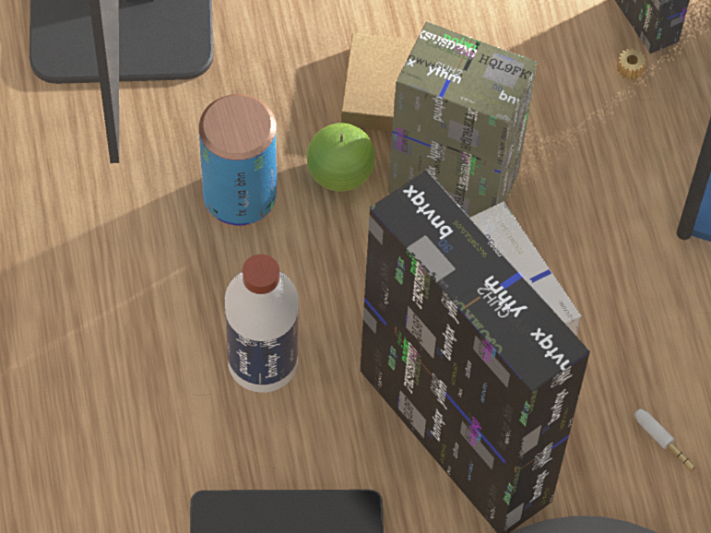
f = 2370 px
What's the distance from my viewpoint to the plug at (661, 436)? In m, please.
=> 2.01
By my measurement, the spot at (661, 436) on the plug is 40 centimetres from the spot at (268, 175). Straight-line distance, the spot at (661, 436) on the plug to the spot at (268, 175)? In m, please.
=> 0.4
